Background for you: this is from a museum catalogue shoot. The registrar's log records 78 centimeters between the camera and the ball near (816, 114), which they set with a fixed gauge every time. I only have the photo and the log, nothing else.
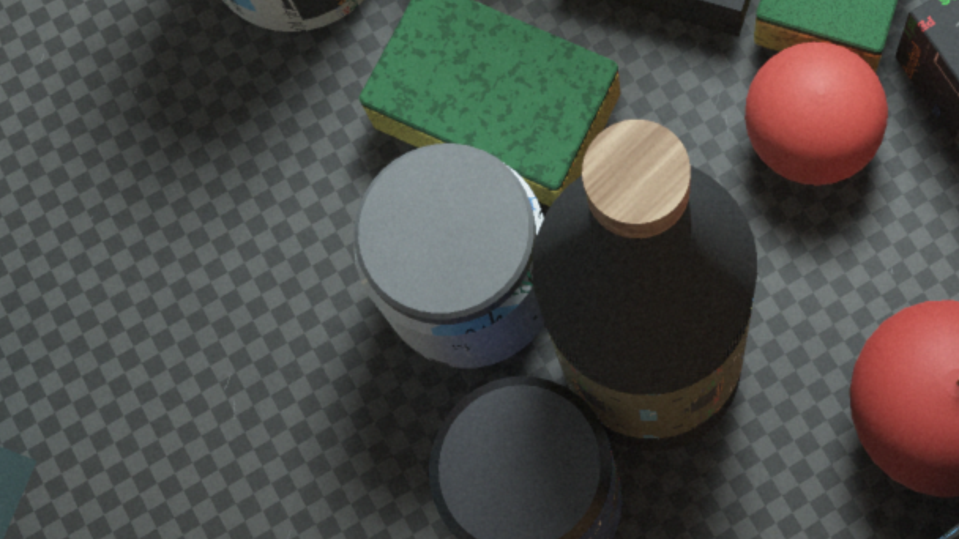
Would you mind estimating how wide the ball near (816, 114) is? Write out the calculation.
Distance: about 78.0 cm (given)
Endpoints: (745, 113), (887, 113)
Size in pixels = 887 - 745 = 142 px
Focal length: about 1840 px
True size = distance * size in pixels / focal length = 78.0 * 142 / 1840 = 6.0 cm
